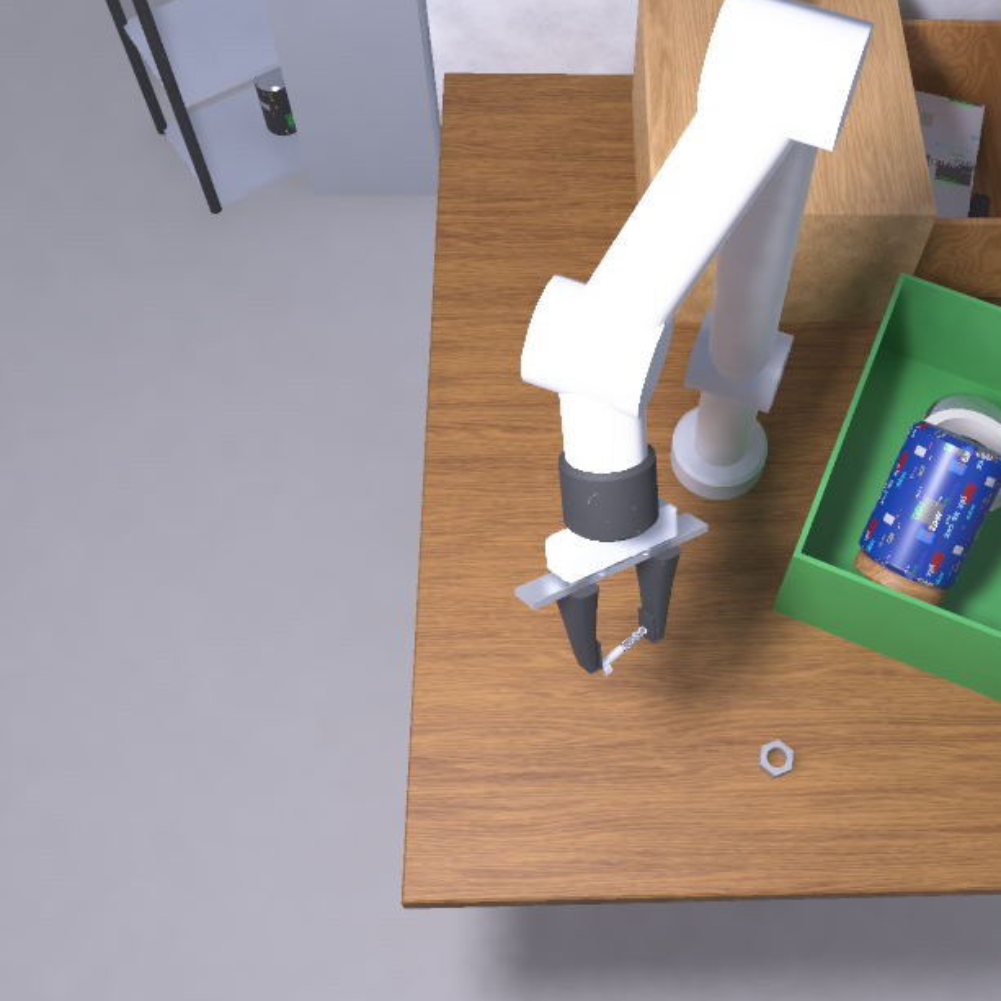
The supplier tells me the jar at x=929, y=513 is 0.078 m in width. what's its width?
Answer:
0.078 m
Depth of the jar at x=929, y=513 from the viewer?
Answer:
0.996 m
